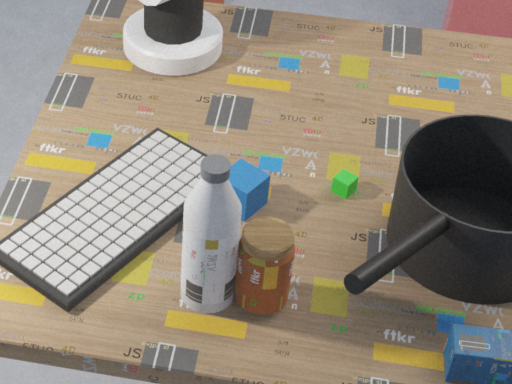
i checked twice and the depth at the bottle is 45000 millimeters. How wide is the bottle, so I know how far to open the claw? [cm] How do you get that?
45000 millimeters can't be right, so I'll go by the picture.
Depth ≈ 105.2 cm
Edge pixels: (183, 232), (239, 235)
Size in pixels = √((239 - 183)² + (235 - 232)²) = 56 px
Focal length ≈ 1010 px
Actual size = depth · size in pixels / focal length = 105.2 · 56 / 1010 = 5.8 cm
